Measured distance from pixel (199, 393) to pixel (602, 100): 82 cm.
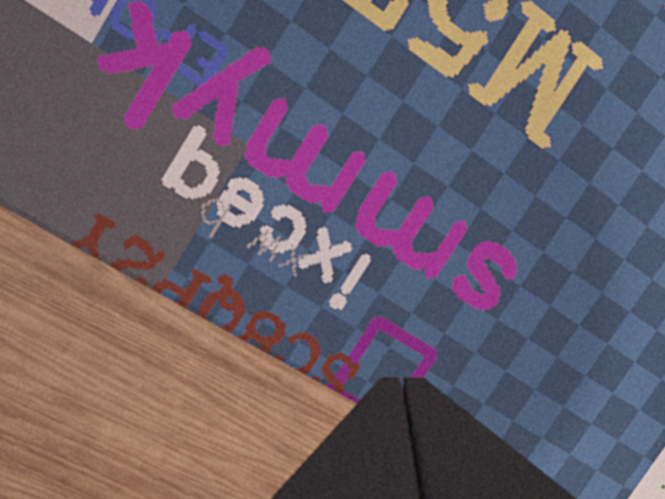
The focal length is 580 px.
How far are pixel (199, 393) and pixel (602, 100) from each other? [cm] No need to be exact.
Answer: 82 cm.
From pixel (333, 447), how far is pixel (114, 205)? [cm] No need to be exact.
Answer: 9 cm.
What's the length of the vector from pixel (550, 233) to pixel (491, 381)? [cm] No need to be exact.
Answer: 5 cm.
